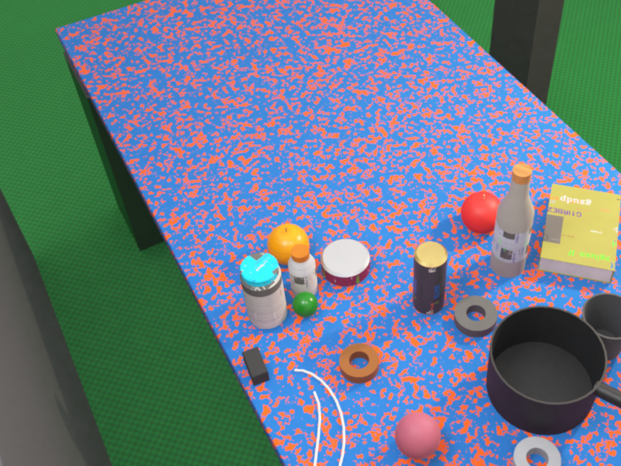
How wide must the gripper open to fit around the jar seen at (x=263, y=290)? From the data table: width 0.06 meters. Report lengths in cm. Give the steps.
Physical size = 6.0 cm, as given
Answer: 6.0 cm
